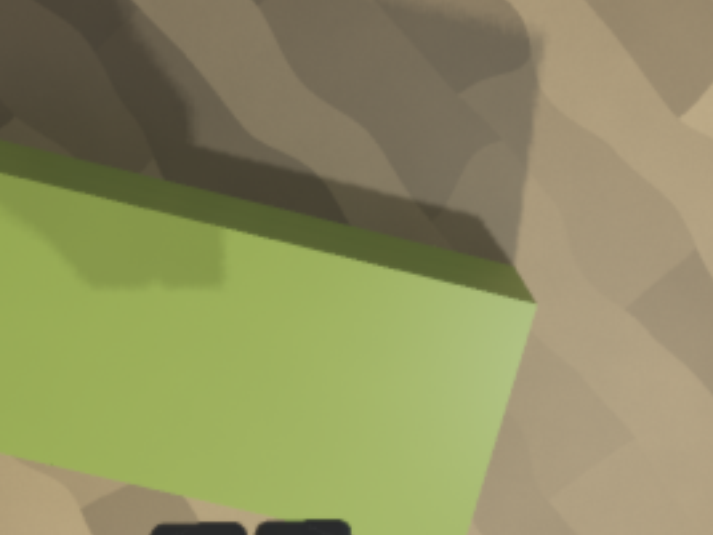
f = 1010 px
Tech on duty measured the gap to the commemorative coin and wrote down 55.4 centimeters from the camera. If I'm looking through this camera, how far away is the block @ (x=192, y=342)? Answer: 18.3 centimeters
